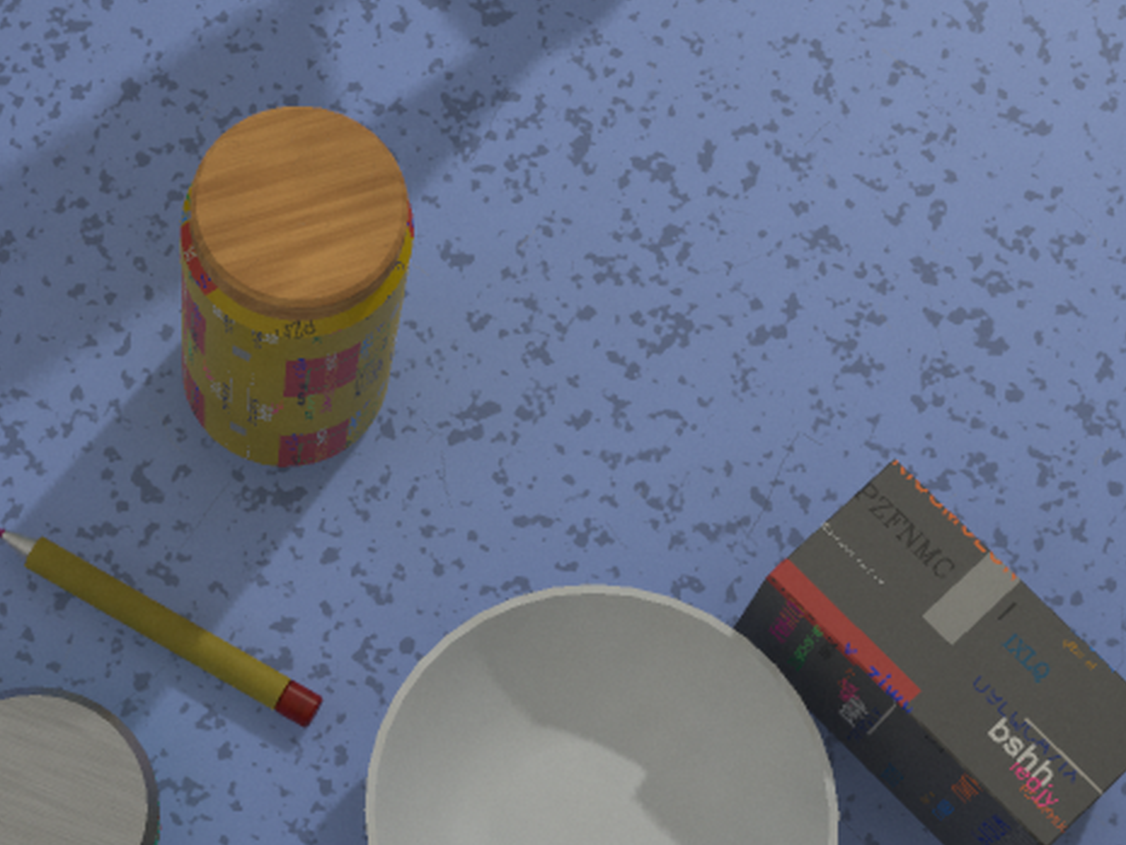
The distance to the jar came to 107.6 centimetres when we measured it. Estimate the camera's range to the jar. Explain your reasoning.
Distance ≈ 107.6 cm (your figure)
Answer: 107.6 cm
